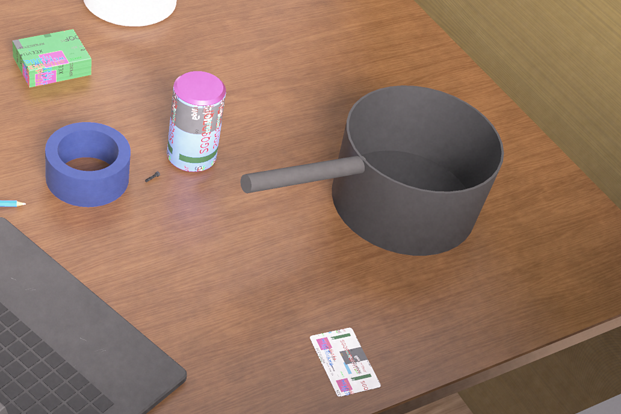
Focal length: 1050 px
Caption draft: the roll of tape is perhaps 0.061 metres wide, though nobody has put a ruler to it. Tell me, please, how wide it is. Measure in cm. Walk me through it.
Depth ≈ 129.2 cm
Edges: (45, 164), (129, 164)
Apparent span = 129 - 45 = 84 px
Physical span = depth × apparent span / focal length = 129.2 × 84 / 1050 = 10.3 cm
